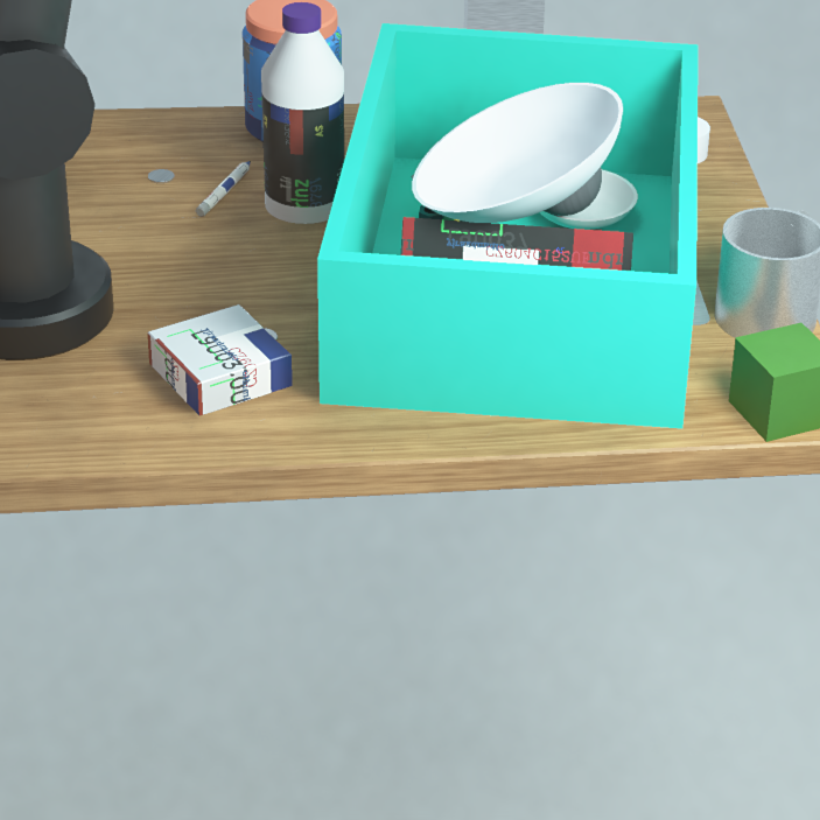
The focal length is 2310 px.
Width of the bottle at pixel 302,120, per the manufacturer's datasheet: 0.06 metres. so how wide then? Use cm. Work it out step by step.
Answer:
Actual size = 6.0 cm (from the question)
So the width is 6.0 cm.
